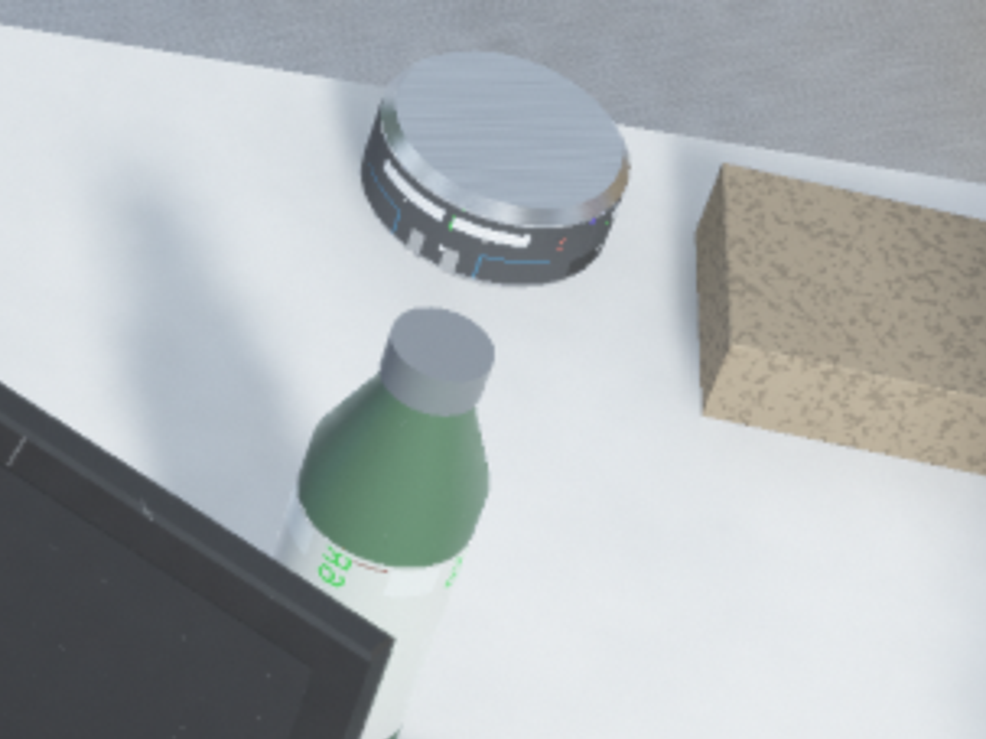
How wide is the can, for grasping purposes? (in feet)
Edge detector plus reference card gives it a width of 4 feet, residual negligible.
It looks closer to 0.3 feet, so I'd double-check that 4 feet.
